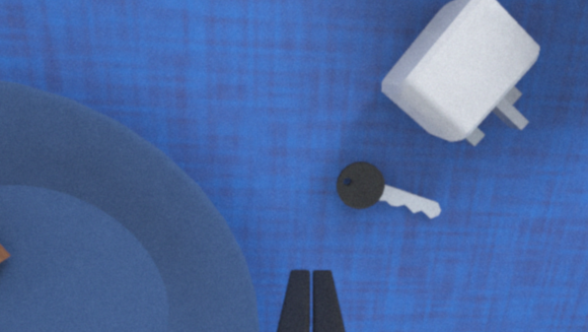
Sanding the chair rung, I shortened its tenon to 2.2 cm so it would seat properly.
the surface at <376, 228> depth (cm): 18
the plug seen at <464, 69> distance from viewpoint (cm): 13
